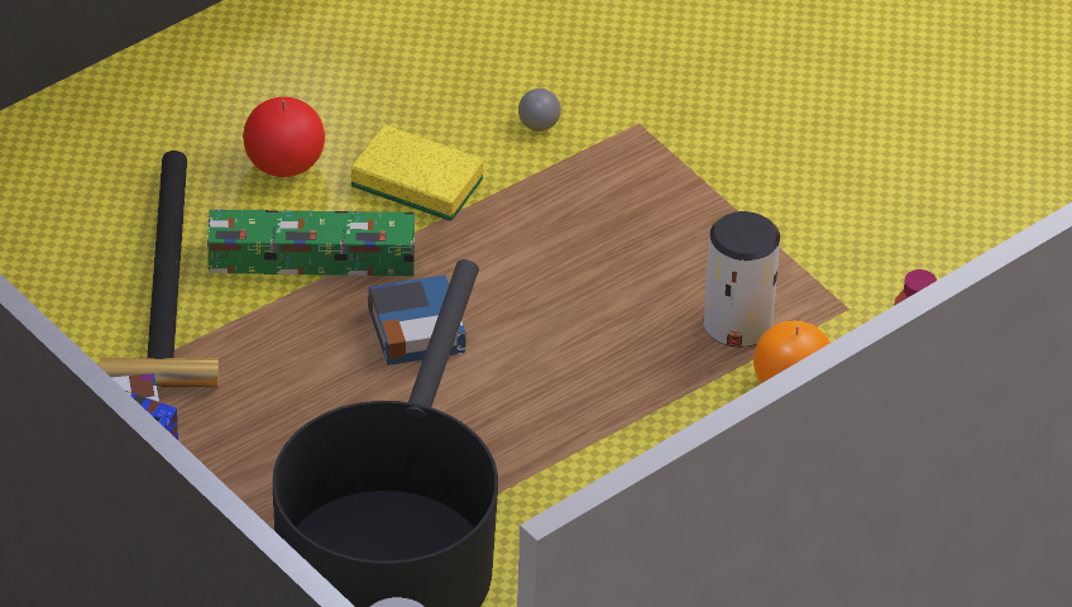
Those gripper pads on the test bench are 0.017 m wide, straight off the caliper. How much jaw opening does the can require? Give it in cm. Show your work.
Depth ≈ 431.2 cm
Edge pixels: (707, 276), (775, 281)
Span in the image = sqrt((775 - 707)^2 + (281 - 276)^2) = 68 px
Focal length ≈ 4600 px
Actual span = depth * span in the image / focal length = 431.2 * 68 / 4600 = 6.4 cm
